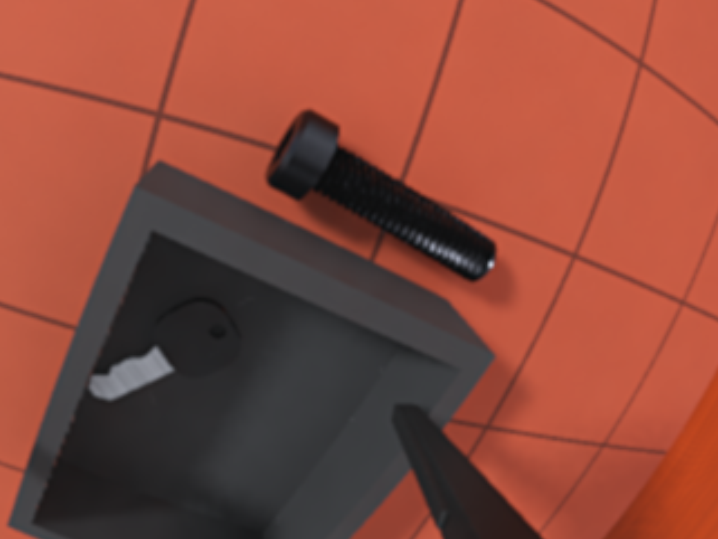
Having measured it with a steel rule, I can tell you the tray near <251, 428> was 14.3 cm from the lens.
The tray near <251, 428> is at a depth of 14.3 cm.
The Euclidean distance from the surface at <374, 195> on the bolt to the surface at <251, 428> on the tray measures 7.6 cm.
